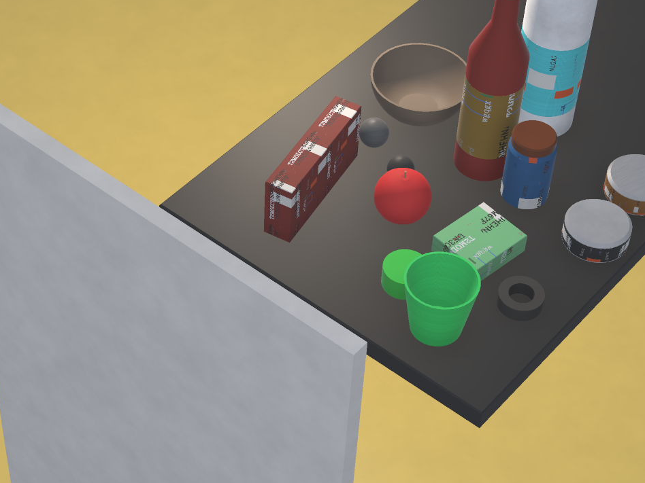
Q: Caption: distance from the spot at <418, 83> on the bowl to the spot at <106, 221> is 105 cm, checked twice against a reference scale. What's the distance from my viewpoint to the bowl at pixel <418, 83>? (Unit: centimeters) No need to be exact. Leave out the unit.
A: 324
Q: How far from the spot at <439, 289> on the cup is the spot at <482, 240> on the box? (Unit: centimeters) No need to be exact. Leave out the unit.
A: 14
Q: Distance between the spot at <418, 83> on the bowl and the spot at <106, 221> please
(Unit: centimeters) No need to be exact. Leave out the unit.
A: 105
